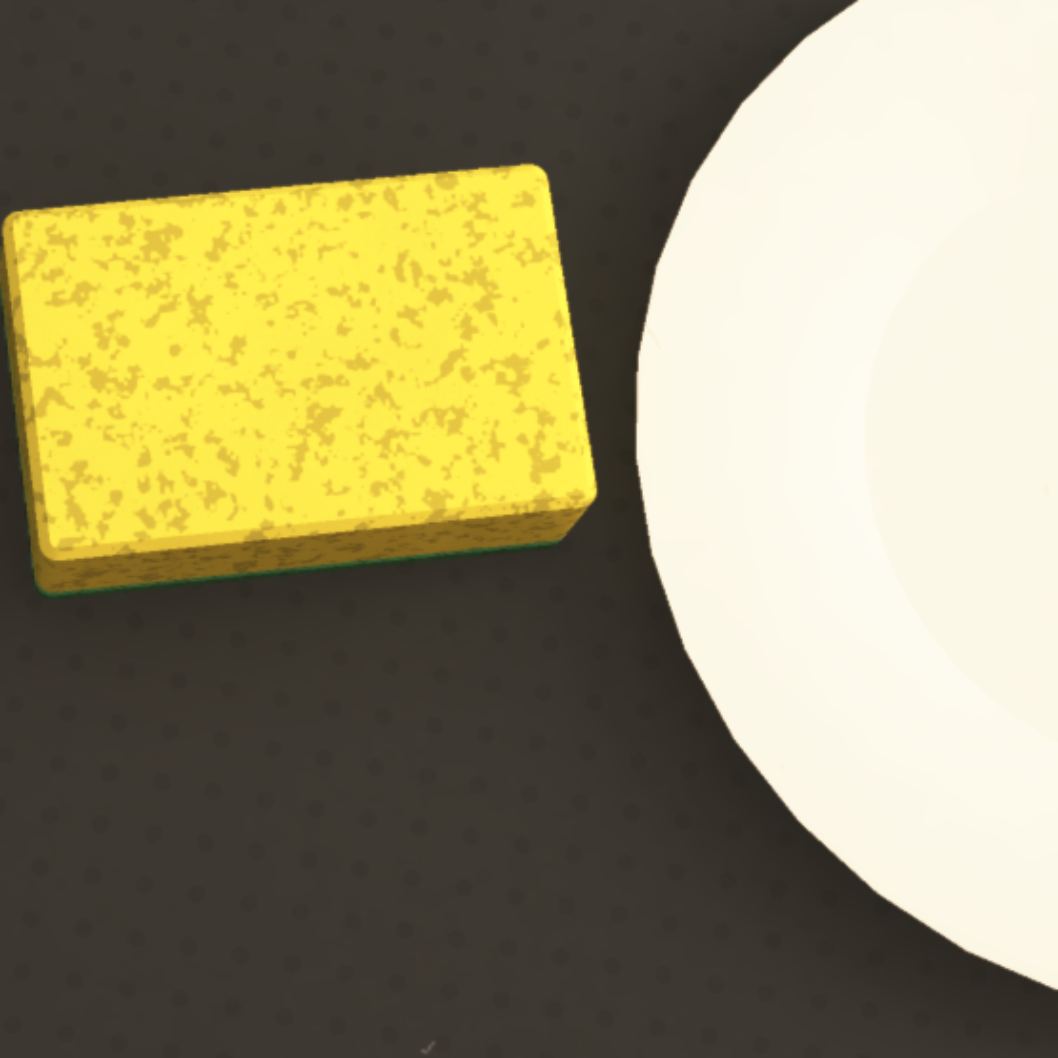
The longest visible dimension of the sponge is 4.4 inches.
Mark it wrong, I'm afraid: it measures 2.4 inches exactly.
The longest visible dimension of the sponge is 2.4 inches.
